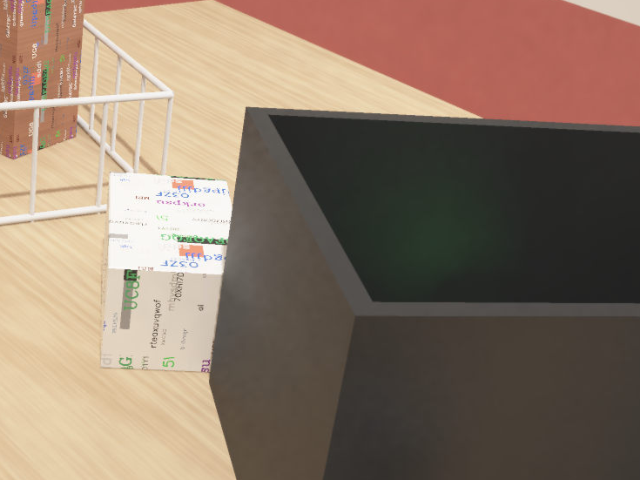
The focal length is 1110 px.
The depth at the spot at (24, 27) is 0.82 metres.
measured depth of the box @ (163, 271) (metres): 0.61
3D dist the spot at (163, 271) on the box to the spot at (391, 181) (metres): 0.13
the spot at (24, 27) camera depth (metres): 0.82
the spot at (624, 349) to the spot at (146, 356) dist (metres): 0.3
